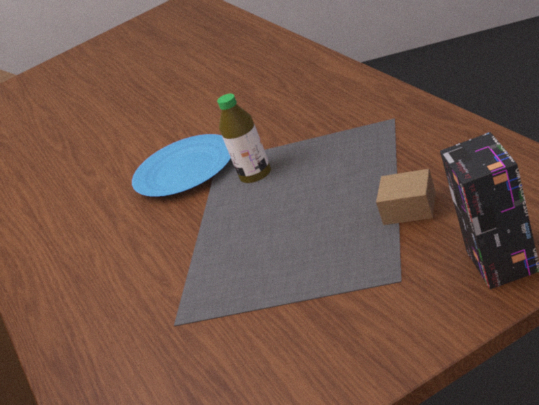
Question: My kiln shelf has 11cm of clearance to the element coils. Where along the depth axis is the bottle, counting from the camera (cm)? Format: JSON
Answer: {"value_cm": 154.4}

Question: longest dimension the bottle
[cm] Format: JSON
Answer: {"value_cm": 15.8}

